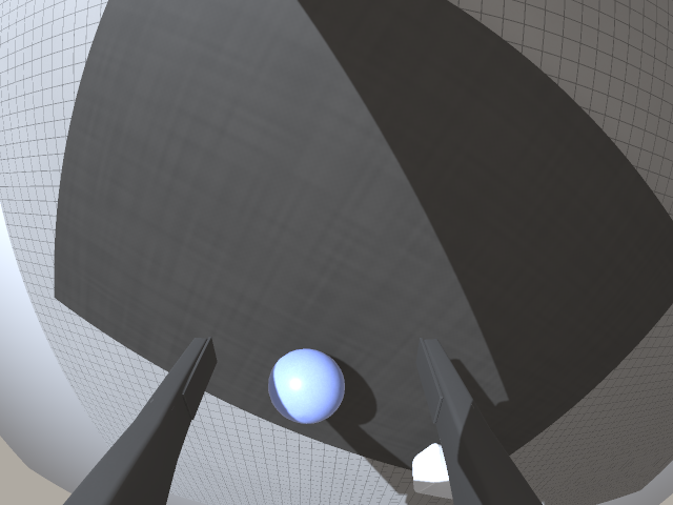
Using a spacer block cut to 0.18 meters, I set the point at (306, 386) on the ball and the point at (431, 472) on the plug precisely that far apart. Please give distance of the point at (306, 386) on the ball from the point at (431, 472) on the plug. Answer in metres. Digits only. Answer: 0.18
